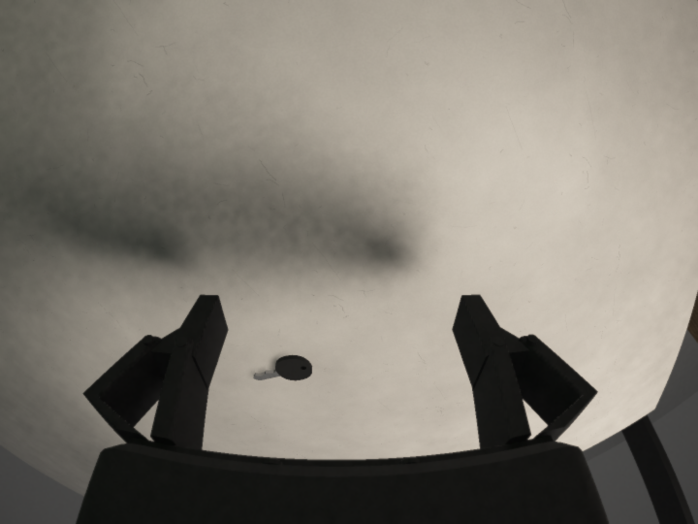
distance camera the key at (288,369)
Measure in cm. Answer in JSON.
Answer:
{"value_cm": 21.7}
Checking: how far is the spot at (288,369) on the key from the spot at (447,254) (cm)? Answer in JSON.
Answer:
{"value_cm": 12.7}
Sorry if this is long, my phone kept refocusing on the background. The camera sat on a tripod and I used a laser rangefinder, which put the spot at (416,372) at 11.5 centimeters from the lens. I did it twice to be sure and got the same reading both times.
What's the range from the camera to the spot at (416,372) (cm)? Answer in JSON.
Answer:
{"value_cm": 11.5}
